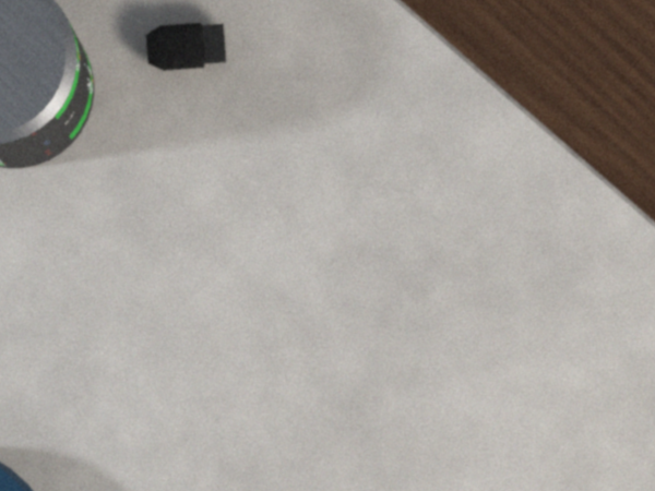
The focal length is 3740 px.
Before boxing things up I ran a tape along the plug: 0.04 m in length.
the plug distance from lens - 1.93 m
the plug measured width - 0.02 m
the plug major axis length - 0.04 m
